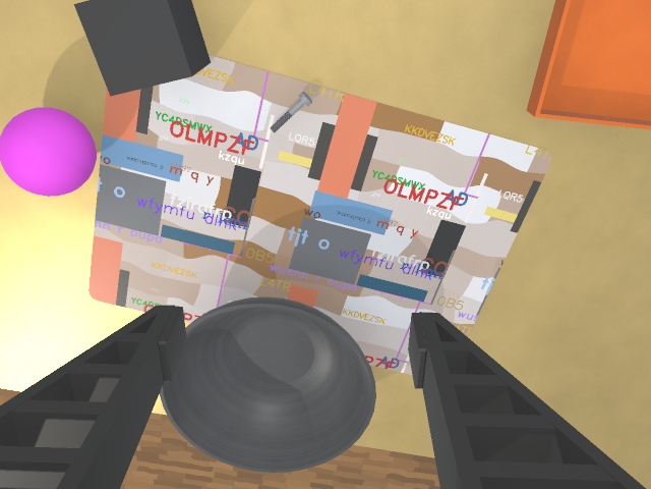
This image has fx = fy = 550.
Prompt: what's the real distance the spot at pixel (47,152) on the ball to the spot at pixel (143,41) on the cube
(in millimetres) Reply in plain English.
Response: Around 92 mm.

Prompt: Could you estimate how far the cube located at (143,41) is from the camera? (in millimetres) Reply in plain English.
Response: Maybe 307 mm.

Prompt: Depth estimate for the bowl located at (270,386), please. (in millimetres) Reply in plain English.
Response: It's 474 mm away.

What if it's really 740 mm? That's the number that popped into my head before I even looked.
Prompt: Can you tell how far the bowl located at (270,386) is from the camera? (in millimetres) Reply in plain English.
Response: Close to 474 mm.

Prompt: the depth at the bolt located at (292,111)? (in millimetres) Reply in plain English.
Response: The camera is 365 mm from the bolt located at (292,111).

